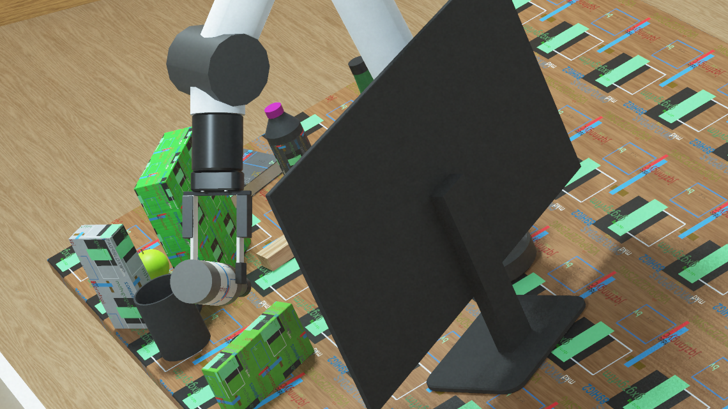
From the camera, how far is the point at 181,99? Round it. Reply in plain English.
About 7.7 m.
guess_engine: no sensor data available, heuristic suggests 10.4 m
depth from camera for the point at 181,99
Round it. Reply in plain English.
I'd estimate 7.7 m.
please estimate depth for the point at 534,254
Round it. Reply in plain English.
I'd estimate 4.3 m.
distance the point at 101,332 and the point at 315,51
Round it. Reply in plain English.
Roughly 1.2 m.
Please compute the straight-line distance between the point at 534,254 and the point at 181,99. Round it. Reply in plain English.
That's roughly 3.5 m.
